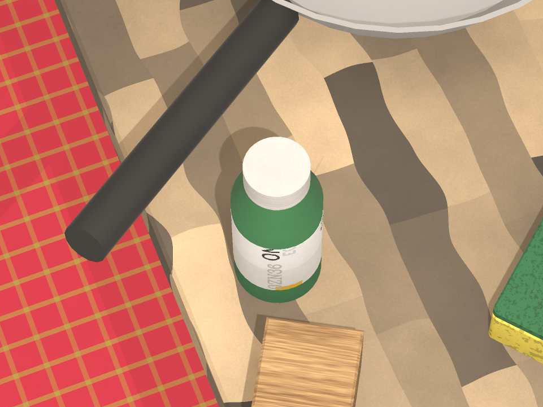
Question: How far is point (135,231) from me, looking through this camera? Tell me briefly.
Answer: Looks like 185 cm.

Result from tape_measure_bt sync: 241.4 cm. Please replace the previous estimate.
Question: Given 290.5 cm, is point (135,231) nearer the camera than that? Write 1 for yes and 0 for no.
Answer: 1

